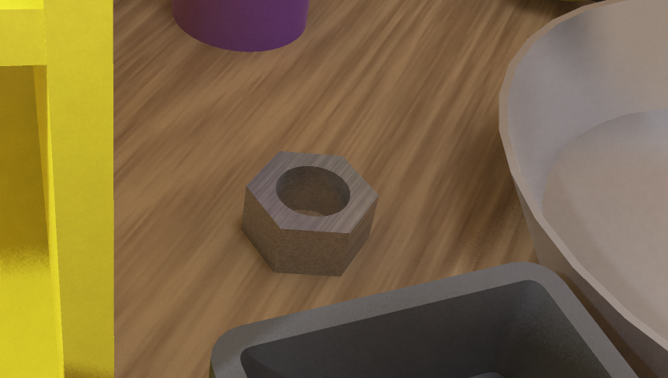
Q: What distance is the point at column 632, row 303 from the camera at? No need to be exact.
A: 33 centimetres
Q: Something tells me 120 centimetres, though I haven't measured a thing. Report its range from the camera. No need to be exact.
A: 33 centimetres
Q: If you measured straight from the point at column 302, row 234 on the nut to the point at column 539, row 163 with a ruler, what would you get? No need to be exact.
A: 11 centimetres
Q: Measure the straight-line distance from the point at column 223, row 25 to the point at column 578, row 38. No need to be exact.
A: 14 centimetres
